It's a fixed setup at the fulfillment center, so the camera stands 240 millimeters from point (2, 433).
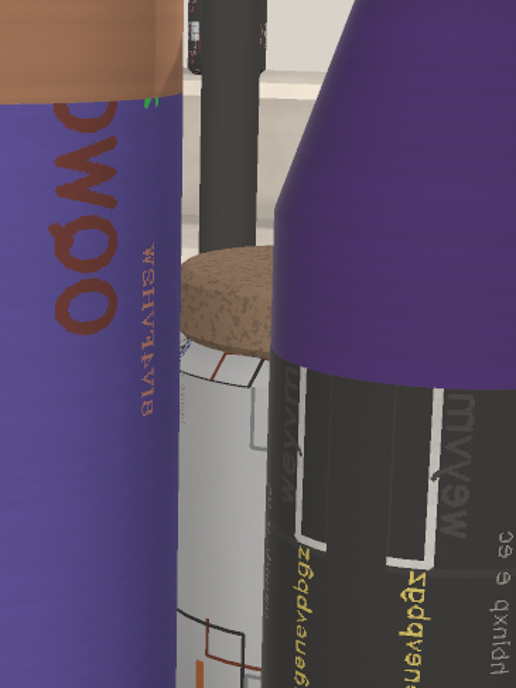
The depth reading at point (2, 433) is 240 millimeters.
